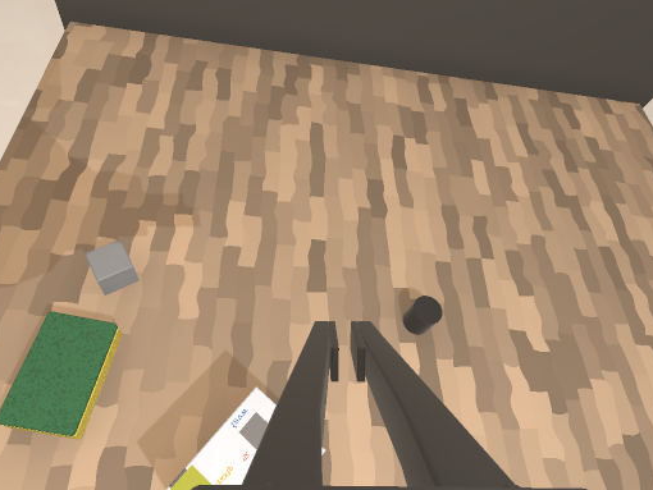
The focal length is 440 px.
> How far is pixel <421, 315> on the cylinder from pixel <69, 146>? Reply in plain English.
Close to 44.6 centimeters.
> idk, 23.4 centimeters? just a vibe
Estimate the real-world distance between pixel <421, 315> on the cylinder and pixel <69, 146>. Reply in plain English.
44.6 centimeters or so.
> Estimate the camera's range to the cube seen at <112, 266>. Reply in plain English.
Close to 40.7 centimeters.
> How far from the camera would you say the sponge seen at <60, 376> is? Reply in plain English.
35.9 centimeters or so.
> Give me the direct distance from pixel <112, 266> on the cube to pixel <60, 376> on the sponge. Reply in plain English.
I get 10.3 centimeters.
